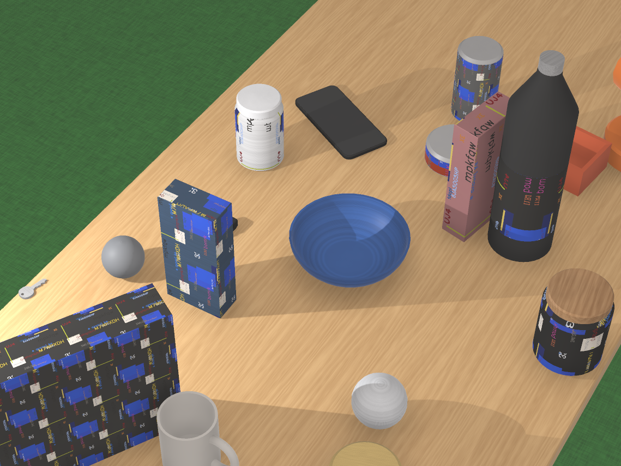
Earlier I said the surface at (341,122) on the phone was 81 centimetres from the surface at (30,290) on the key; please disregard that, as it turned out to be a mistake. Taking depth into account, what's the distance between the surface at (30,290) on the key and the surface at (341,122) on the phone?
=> roughly 53 centimetres
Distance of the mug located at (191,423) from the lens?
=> roughly 151 centimetres
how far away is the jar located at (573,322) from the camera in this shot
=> roughly 153 centimetres
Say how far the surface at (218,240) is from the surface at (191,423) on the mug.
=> roughly 22 centimetres
